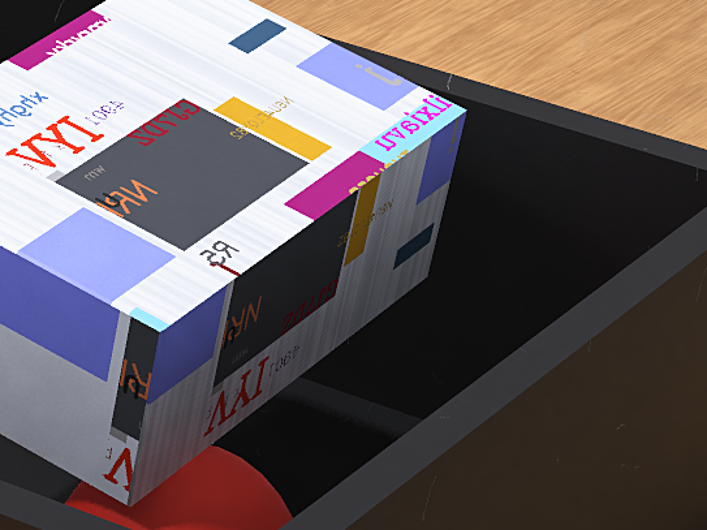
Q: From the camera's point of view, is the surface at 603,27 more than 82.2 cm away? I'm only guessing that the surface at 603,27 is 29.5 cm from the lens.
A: yep
